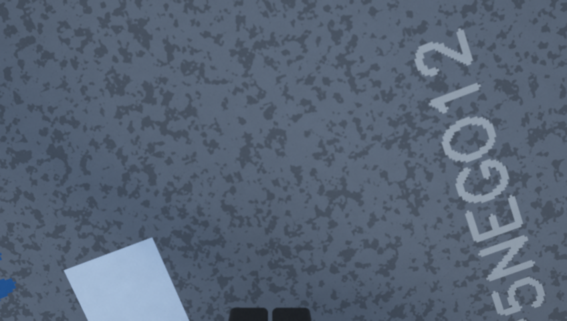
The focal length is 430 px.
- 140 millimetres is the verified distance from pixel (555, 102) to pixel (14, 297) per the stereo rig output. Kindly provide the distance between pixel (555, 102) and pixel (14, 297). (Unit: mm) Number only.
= 140
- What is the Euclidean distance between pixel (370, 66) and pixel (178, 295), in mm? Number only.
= 73
